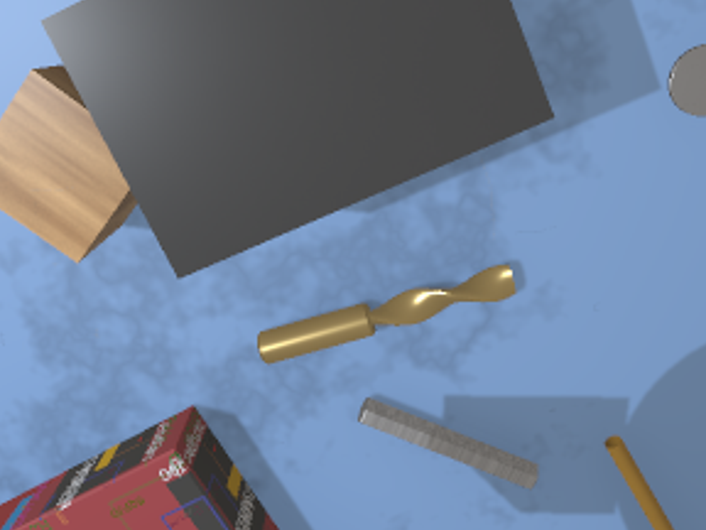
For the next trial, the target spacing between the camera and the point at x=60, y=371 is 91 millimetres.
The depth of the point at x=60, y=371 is 231 millimetres.
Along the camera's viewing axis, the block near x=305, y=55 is 131 millimetres out.
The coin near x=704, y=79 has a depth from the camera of 197 millimetres.
